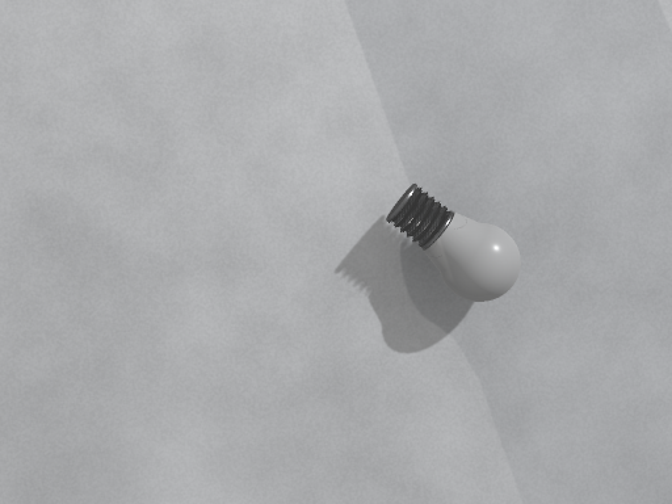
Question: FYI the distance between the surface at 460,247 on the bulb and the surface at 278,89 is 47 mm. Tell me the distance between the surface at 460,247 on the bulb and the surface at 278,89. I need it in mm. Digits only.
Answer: 47

